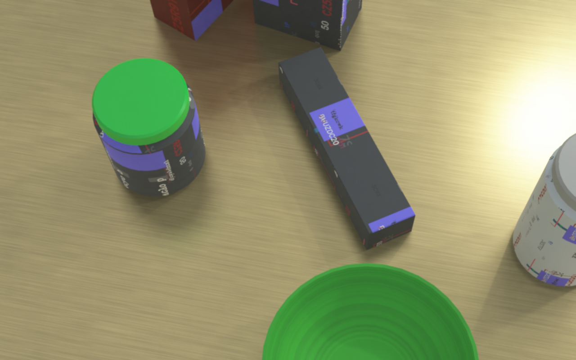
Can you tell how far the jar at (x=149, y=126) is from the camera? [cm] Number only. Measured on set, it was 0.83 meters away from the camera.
83
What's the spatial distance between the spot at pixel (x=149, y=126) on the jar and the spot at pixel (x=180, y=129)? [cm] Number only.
3.5
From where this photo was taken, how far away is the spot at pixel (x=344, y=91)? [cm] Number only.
94.3
